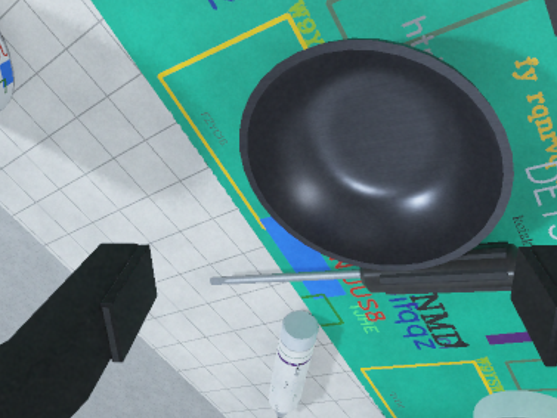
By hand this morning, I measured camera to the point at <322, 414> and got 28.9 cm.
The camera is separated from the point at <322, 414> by 28.9 cm.
